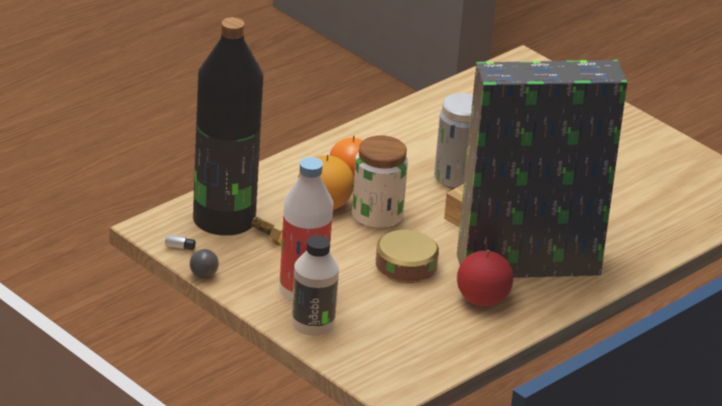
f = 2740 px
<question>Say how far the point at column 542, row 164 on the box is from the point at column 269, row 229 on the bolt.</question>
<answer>40 cm</answer>
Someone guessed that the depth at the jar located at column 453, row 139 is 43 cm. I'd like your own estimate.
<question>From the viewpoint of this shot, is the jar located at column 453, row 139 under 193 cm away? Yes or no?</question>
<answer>No</answer>
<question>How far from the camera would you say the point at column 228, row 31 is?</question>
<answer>362 cm</answer>
